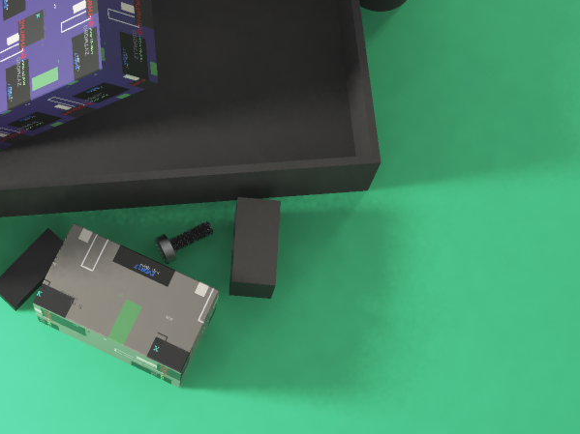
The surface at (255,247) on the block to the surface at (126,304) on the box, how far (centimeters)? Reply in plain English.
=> Around 11 centimeters.
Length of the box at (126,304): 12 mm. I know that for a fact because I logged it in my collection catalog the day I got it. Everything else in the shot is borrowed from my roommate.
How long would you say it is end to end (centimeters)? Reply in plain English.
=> That 12 mm doesn't fit this picture. I'd estimate 12.2 centimeters.
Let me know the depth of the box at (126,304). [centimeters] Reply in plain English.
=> About 112.2 centimeters from the camera.
